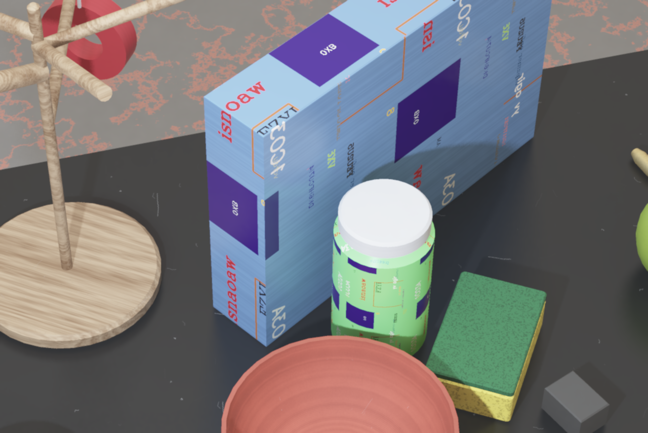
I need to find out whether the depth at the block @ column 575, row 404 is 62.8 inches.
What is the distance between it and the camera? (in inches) 48.2 inches
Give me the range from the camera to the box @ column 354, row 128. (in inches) 47.9 inches
